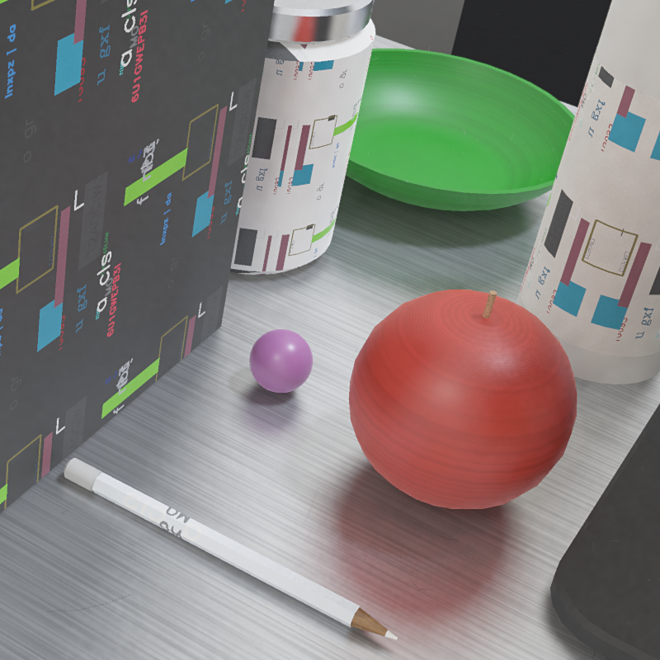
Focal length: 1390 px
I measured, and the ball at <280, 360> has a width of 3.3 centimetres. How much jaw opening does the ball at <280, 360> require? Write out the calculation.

Real size = 3.3 cm (from the question)
There's nothing to calculate: the width is 3.3 cm.
